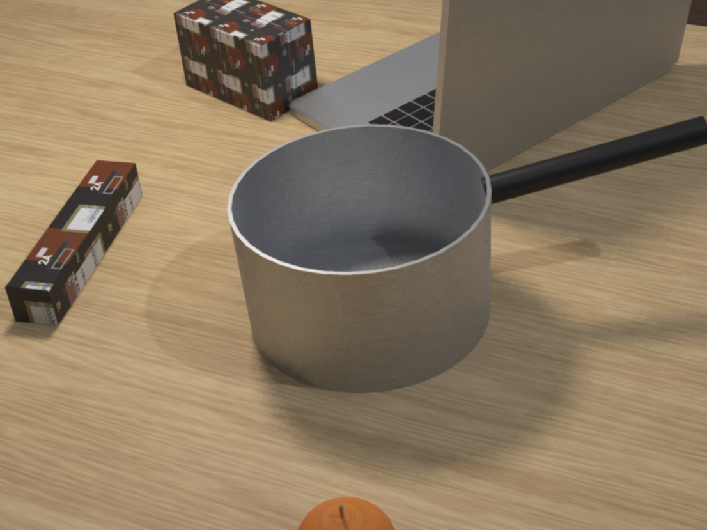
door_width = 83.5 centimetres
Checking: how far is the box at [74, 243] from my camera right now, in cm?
109.7

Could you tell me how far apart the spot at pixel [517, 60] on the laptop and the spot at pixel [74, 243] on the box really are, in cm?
41.2

